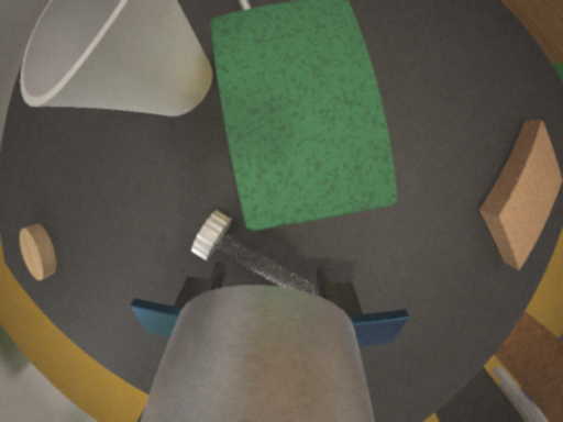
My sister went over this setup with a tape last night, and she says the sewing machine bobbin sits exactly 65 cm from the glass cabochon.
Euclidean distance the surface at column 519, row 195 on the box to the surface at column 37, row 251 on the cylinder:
44 cm
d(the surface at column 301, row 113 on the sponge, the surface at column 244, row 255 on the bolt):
8 cm
